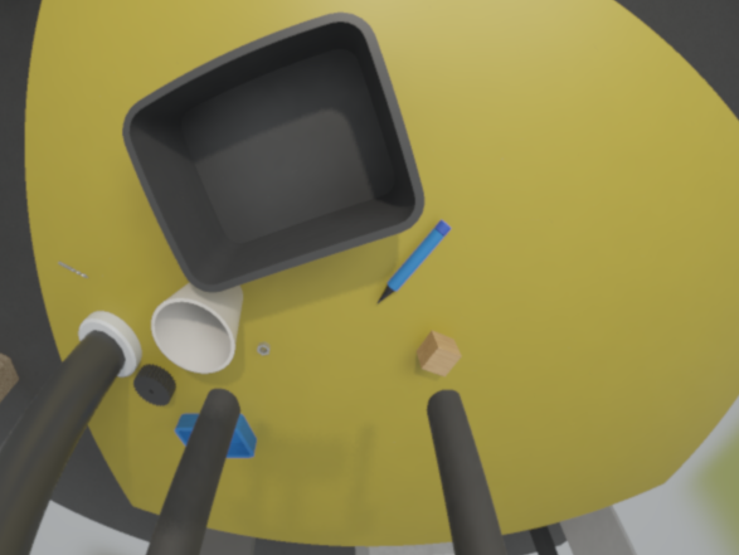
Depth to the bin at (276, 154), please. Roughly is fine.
Somewhere near 0.27 m.

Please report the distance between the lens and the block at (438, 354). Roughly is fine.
0.34 m, roughly.

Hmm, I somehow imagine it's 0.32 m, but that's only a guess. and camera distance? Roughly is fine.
0.34 m.

